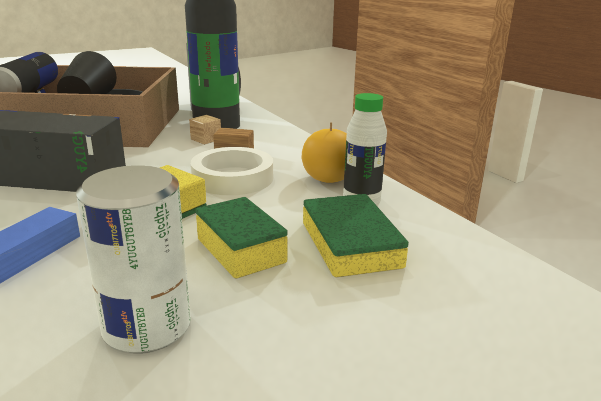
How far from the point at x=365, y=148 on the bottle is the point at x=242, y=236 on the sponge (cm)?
18.6 cm
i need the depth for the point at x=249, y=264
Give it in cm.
47.1 cm
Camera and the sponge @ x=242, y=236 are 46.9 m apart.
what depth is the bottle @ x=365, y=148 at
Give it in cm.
57.8 cm
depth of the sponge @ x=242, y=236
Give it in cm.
That 46.9 m doesn't fit this picture. I'd estimate 46.9 cm.
